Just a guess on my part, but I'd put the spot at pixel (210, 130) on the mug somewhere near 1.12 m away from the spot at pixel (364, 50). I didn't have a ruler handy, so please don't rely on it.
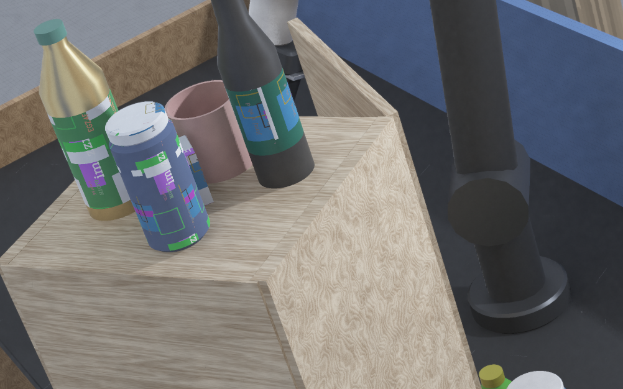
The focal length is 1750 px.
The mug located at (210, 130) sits 1.77 m from the camera.
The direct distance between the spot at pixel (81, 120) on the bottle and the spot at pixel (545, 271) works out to 0.94 m.
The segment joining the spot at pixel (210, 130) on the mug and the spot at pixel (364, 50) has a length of 1.44 m.
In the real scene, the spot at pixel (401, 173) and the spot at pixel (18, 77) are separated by 3.62 m, point to point.
